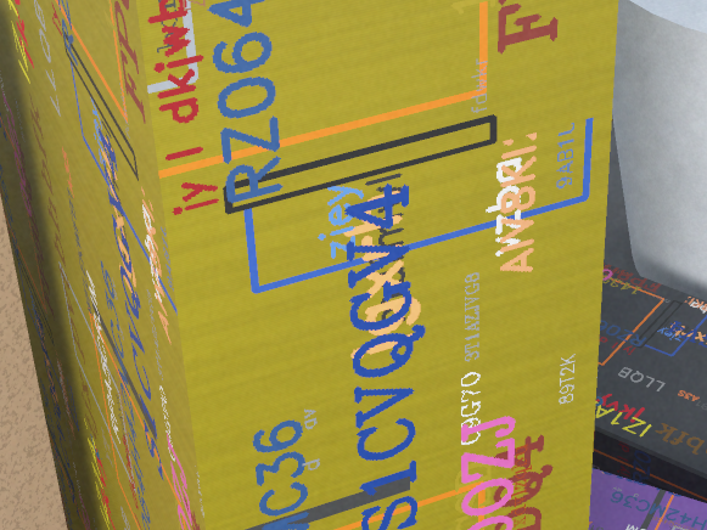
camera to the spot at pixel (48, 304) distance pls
Seen from the camera, the spot at pixel (48, 304) lies at a depth of 29.5 cm.

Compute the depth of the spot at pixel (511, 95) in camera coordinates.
The spot at pixel (511, 95) has a depth from the camera of 17.9 cm.

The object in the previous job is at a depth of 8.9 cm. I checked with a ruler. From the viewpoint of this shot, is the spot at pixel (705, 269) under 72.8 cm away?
Yes

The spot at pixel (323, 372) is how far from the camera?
The camera sees the spot at pixel (323, 372) at a depth of 19.1 cm.

